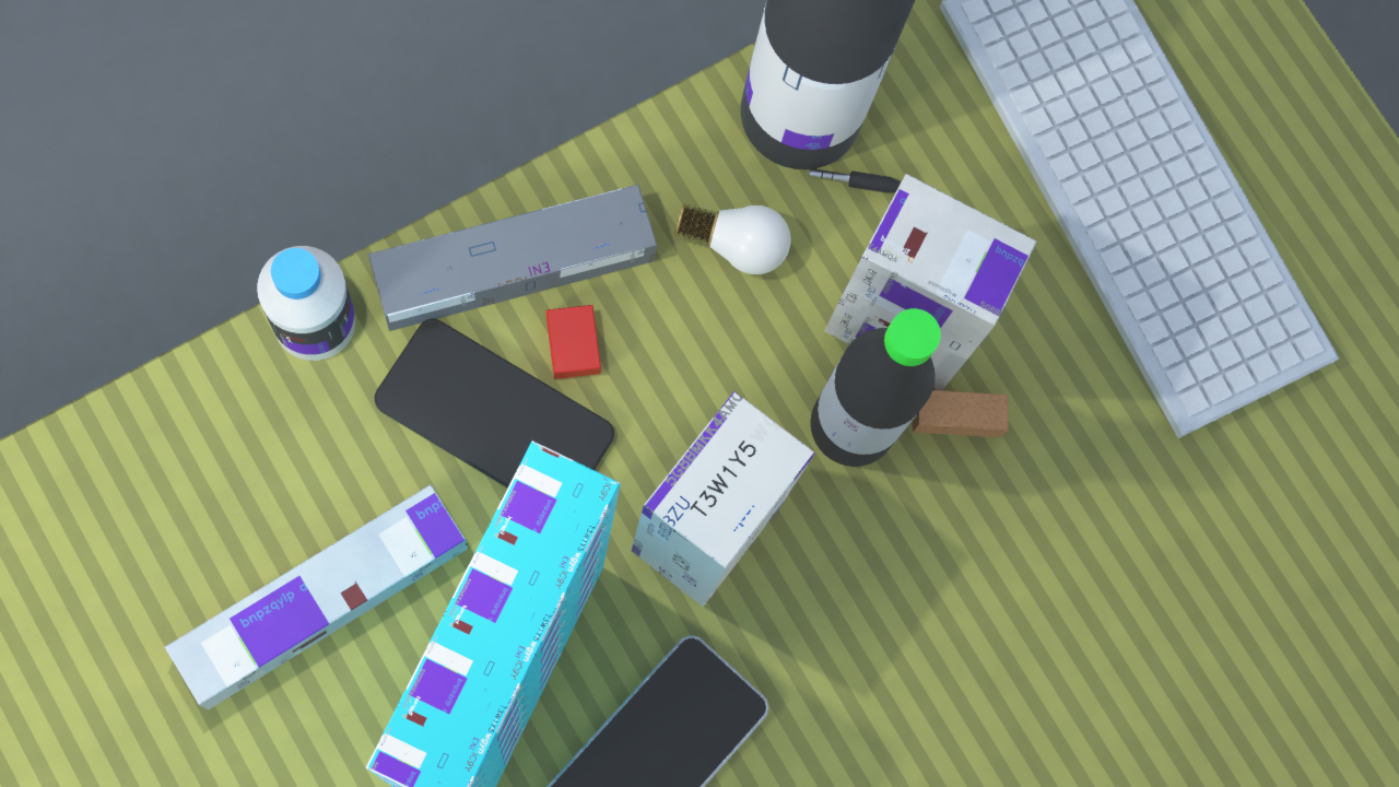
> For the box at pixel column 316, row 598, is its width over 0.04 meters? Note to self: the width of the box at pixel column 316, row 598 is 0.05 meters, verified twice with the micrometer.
Yes.
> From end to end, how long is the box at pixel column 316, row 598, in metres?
0.21 meters.
